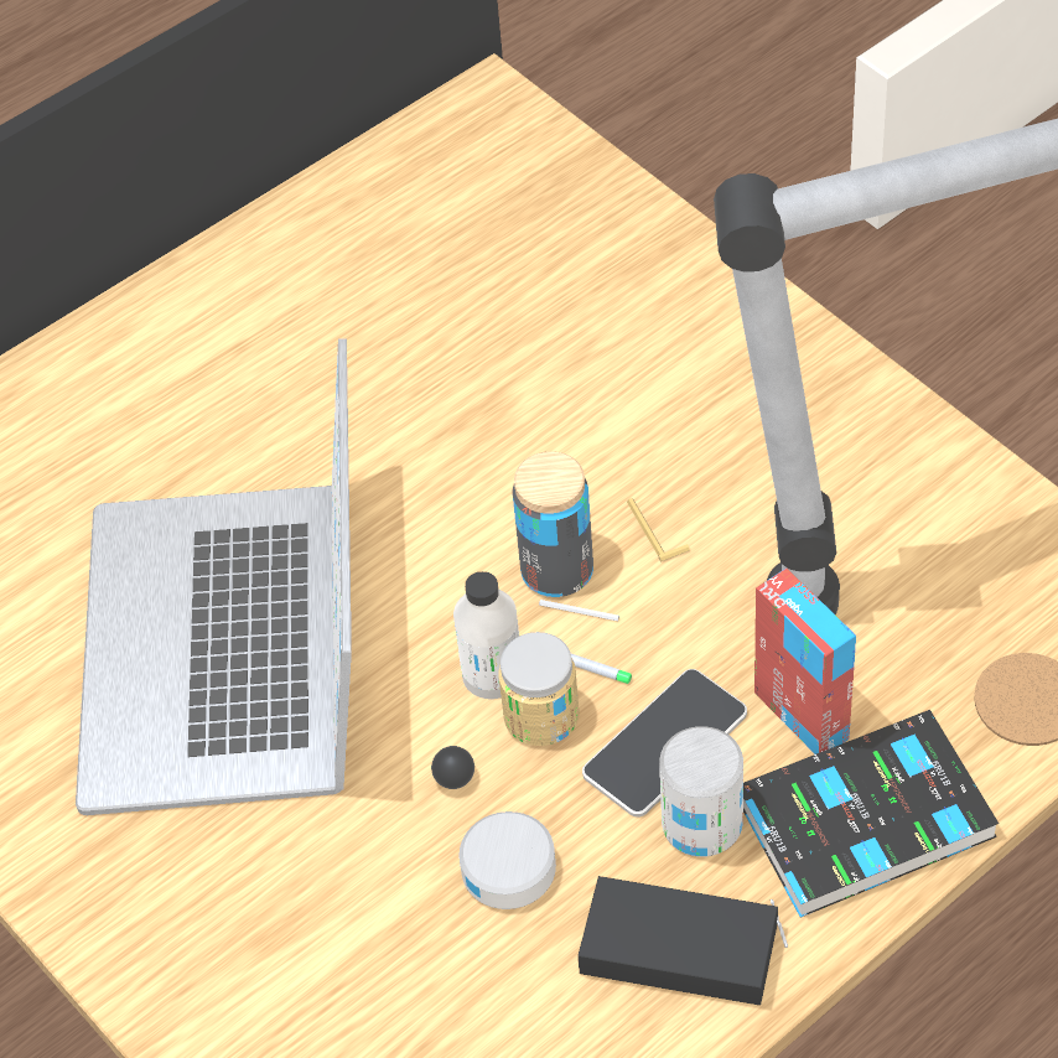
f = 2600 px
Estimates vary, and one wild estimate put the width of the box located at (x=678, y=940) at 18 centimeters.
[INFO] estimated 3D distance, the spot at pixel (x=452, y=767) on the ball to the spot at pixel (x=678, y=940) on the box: 27 centimeters
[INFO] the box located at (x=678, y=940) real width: 9 centimeters
